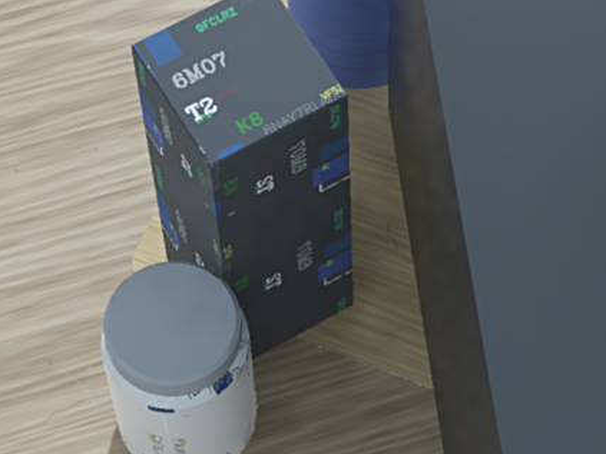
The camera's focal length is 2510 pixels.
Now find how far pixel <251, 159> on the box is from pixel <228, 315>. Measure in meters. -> 0.086 m
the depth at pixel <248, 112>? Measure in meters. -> 0.995 m
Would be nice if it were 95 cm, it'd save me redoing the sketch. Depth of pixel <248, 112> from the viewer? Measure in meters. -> 0.995 m
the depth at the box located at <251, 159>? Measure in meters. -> 0.998 m
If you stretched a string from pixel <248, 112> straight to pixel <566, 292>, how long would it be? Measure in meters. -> 0.168 m
